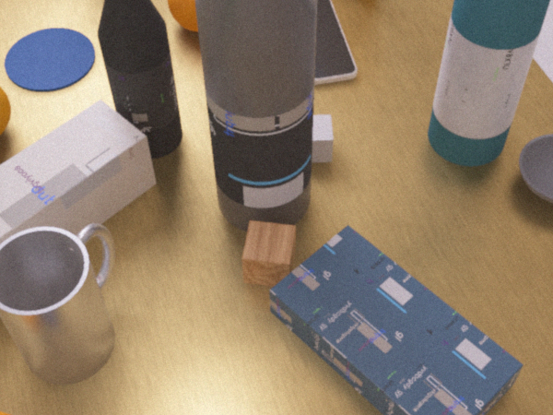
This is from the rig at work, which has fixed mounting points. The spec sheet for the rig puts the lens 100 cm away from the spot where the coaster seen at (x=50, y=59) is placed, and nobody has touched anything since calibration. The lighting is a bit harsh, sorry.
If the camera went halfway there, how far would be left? 50 cm
